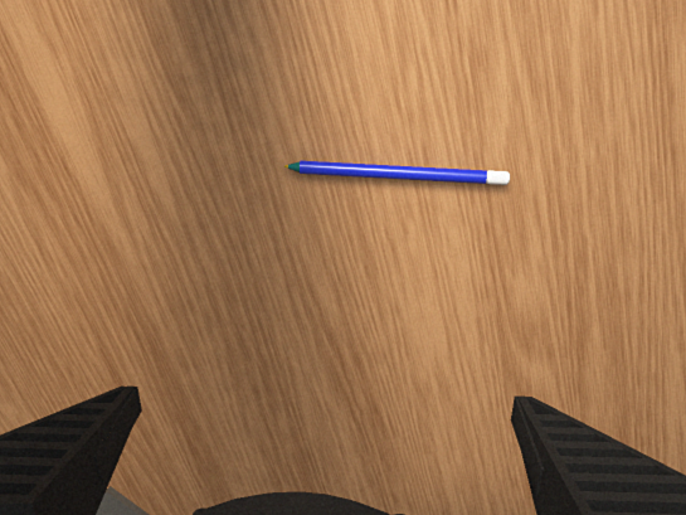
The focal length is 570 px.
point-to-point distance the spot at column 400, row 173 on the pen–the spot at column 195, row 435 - 24.6 centimeters
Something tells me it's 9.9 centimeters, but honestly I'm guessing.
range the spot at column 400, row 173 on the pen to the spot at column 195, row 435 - 24.6 centimeters
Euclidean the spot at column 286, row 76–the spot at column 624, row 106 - 18.2 centimeters
